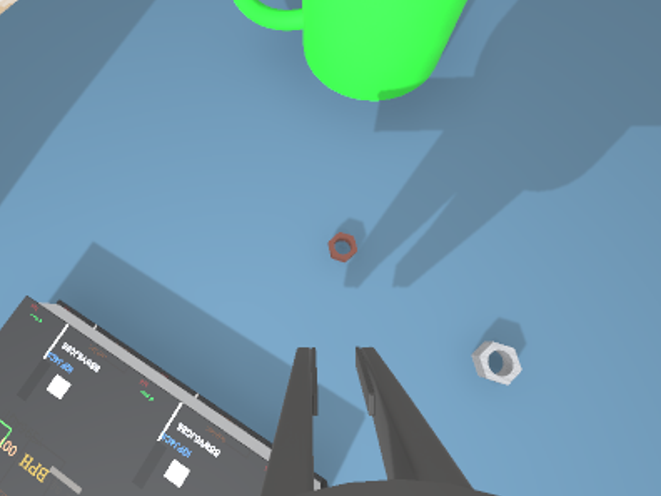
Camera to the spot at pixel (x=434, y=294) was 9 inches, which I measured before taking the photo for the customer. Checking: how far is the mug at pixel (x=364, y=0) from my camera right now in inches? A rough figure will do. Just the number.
7

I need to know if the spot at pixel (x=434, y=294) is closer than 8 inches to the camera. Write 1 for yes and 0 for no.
0

